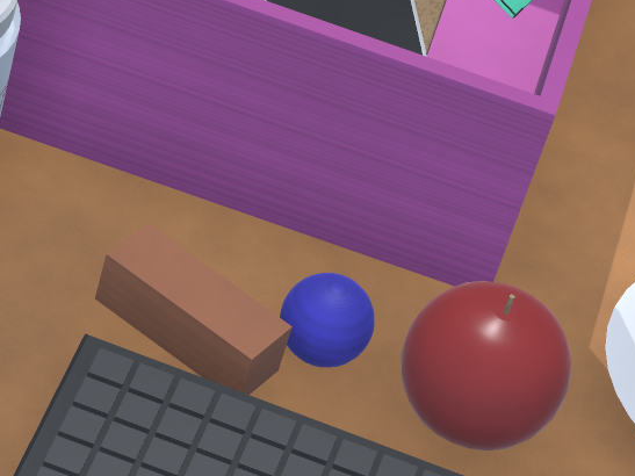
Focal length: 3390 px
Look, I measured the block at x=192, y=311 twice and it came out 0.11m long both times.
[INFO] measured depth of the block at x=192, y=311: 1.8m
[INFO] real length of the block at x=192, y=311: 0.11m
